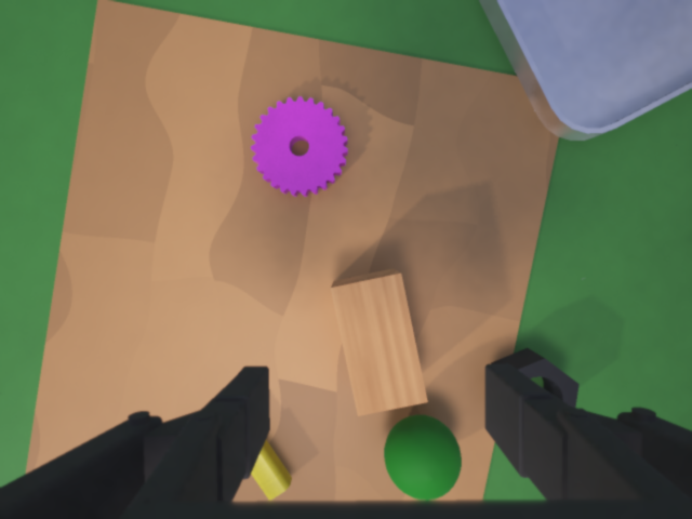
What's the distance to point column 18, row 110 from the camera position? approx. 21.9 centimeters
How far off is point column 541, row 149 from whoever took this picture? approx. 21.4 centimeters
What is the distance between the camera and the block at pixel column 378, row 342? approx. 18.6 centimeters
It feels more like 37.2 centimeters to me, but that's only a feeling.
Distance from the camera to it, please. approx. 18.6 centimeters
